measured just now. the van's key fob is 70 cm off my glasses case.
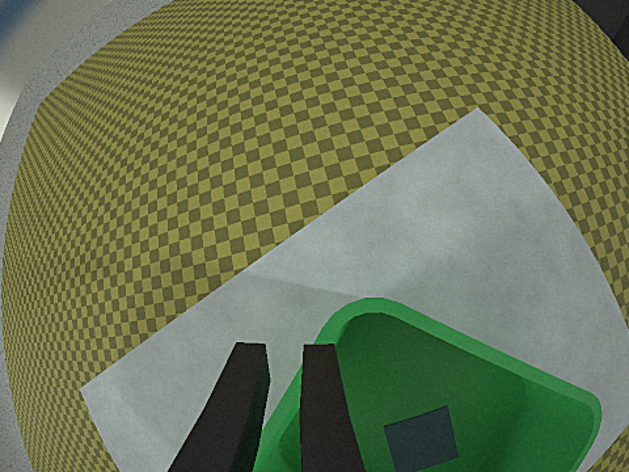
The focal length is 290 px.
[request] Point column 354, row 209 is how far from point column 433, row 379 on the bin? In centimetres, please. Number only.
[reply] 13.8
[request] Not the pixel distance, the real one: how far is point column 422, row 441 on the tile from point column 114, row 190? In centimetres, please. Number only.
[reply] 38.8
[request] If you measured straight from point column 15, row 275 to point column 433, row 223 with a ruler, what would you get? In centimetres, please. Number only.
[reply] 64
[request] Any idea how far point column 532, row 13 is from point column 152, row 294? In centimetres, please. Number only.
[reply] 58.5
